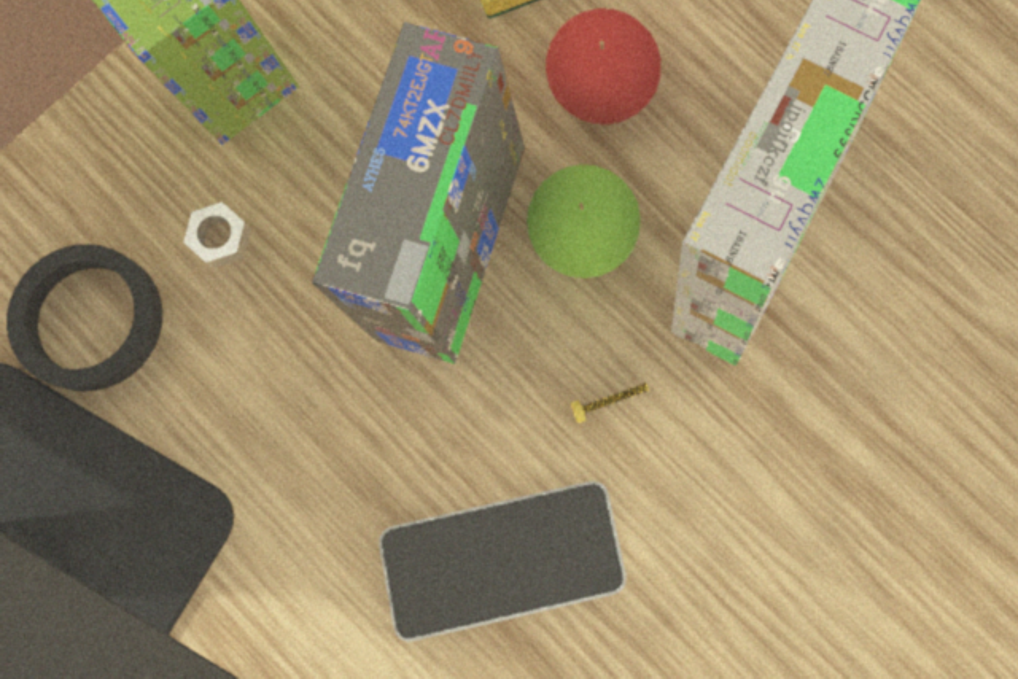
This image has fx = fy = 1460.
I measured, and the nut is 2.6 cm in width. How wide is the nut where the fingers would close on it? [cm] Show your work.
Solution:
Real size: about 2.6 cm (from the question)
There's nothing to calculate: the width is 2.6 cm.
